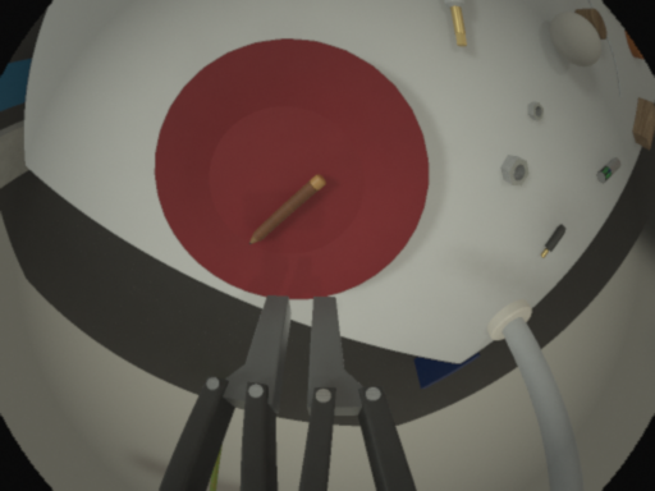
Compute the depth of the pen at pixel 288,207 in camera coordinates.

17.3 centimeters

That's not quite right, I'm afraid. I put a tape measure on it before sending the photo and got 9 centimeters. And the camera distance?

9 centimeters

